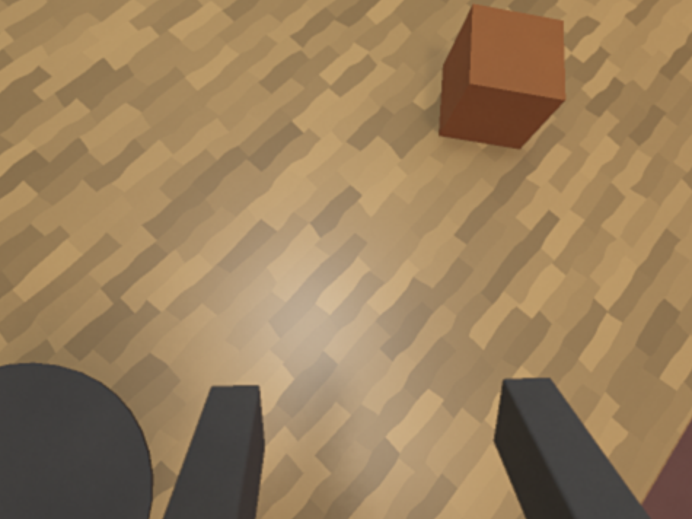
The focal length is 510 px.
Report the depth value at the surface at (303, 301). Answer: Roughly 21.6 cm.
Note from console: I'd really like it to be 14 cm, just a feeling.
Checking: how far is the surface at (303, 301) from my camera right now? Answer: Approximately 21.6 cm.
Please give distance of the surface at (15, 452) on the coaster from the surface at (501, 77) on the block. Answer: Around 23.7 cm.
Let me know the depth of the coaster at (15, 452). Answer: 18.1 cm or so.
